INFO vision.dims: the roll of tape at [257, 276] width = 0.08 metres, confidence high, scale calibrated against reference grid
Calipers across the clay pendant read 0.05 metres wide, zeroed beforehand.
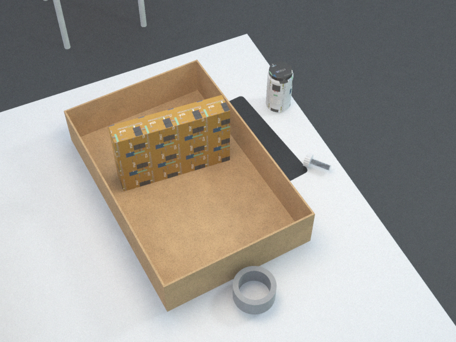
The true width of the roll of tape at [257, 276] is 0.08 metres.
